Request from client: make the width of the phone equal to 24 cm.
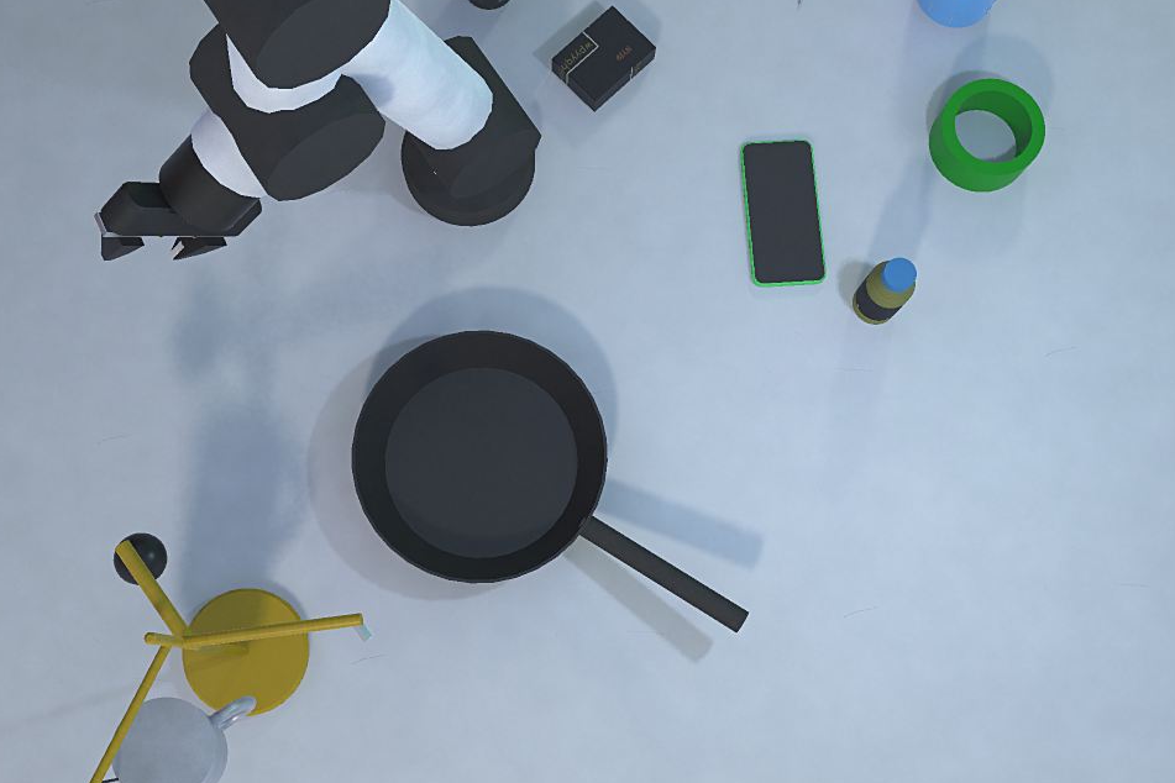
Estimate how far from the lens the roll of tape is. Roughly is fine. Maybe 143 cm.
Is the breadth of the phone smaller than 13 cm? yes
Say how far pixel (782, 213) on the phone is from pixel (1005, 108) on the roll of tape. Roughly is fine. It's about 25 cm.
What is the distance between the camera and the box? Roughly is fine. 143 cm.
